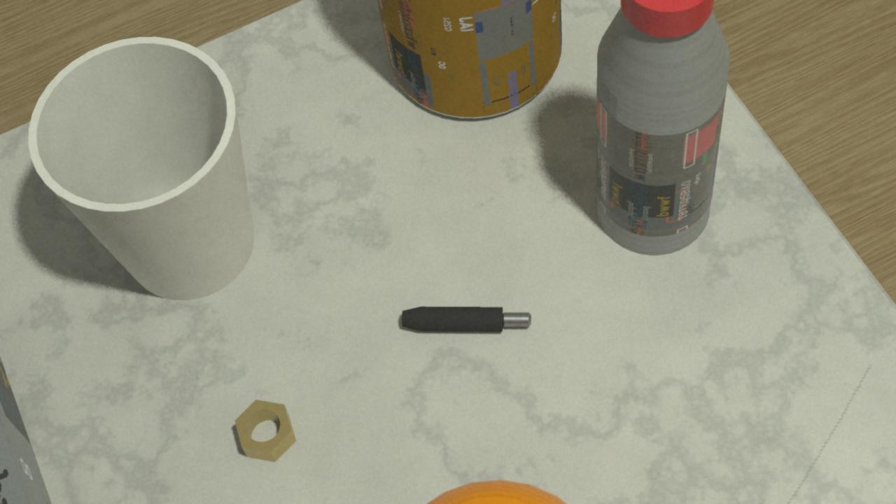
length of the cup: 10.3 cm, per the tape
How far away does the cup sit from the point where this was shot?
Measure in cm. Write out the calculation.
Actual size = 10.3 cm (given)
Opposite edges: (72, 61), (251, 251)
Size in the image = √((251 - 72)² + (251 - 61)²) = 261 px
Focal length ≈ 1480 px
Distance from the camera = focal length · actual size / size in the image = 1480 · 10.3 / 261 = 58.4 cm
